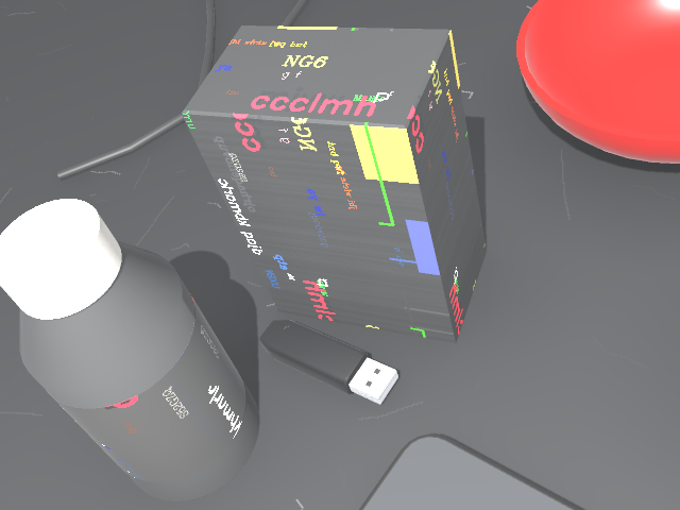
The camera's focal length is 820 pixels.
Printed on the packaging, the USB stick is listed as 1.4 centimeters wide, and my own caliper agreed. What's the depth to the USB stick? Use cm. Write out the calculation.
Real size ≈ 1.4 cm (from the question)
Edge pixels: (318, 380), (336, 340)
Apparent size = √((336 - 318)² + (380 - 340)²) = 44 px
Distance = focal length × real size / apparent size = 820 × 1.4 / 44 = 26.1 cm
